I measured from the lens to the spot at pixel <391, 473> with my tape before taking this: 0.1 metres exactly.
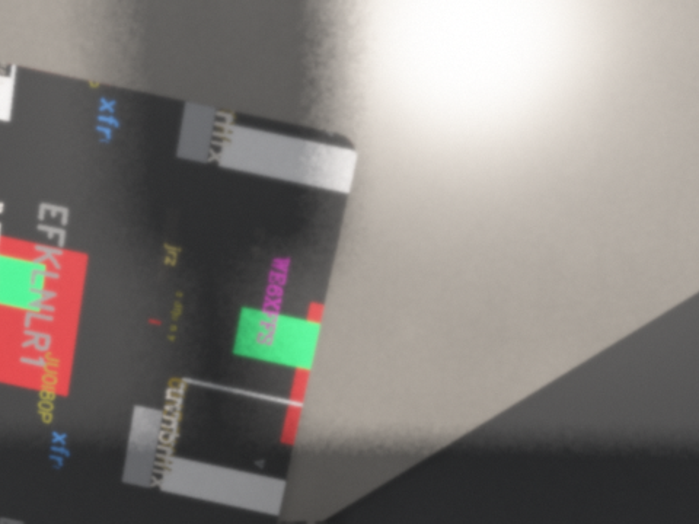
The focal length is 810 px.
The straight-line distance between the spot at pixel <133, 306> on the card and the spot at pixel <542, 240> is 0.05 metres.
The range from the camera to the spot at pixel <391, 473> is 0.1 metres.
